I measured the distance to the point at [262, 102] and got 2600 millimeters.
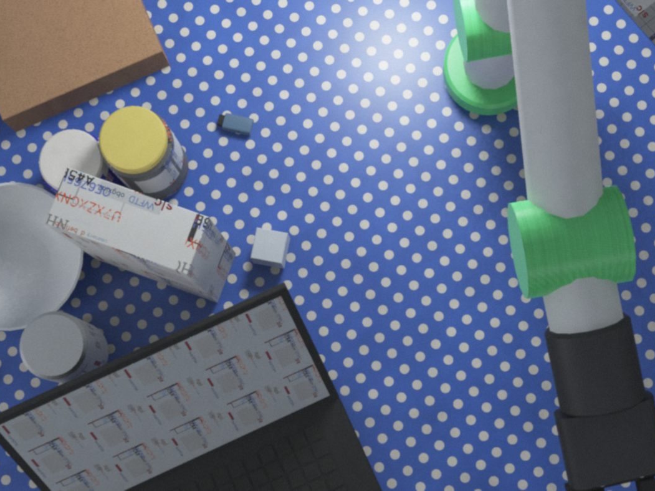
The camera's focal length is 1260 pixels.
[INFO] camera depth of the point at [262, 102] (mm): 2600
